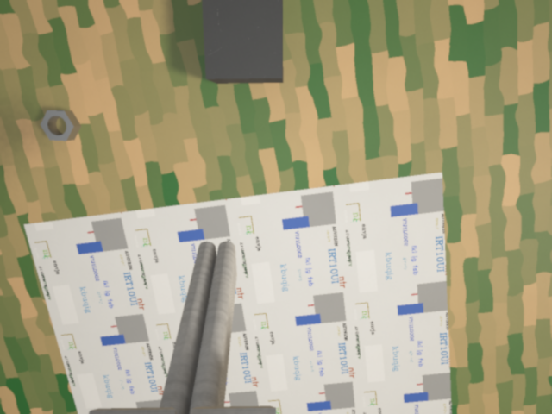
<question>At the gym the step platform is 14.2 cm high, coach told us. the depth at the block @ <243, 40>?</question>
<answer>Approx. 22.2 cm.</answer>
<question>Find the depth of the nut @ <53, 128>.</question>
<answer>Approx. 26.6 cm.</answer>
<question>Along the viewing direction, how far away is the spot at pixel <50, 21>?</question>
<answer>Approx. 25.5 cm.</answer>
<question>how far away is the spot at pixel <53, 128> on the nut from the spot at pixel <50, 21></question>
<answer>Approx. 6.8 cm.</answer>
